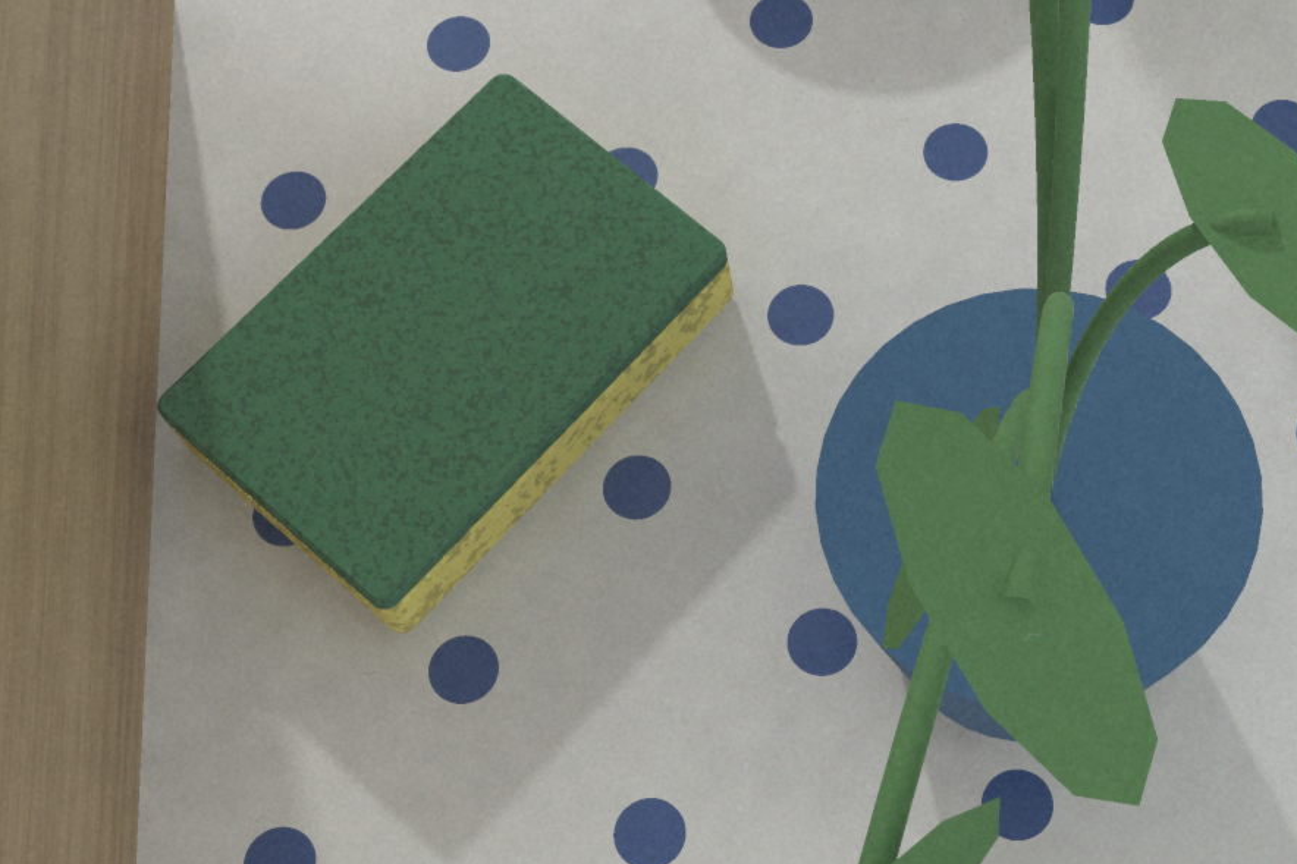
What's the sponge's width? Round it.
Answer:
0.07 meters
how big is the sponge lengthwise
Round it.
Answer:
0.11 meters
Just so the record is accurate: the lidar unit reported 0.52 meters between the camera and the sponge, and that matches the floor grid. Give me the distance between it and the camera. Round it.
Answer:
0.52 meters
